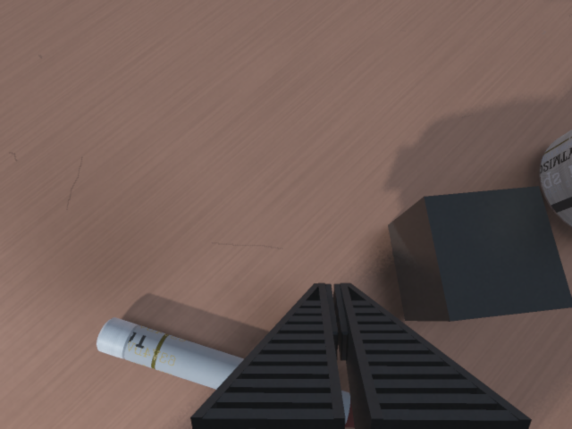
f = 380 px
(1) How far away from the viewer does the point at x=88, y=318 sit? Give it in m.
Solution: approx. 0.156 m
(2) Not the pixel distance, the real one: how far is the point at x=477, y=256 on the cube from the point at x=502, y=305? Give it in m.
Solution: approx. 0.017 m
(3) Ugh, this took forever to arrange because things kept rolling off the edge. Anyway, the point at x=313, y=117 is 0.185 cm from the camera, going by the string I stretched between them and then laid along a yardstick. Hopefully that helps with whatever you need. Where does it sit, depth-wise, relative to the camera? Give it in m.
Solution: 0.185 cm can't be right. It looks like about 0.185 m.
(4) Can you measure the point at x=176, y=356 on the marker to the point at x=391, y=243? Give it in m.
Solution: approx. 0.1 m
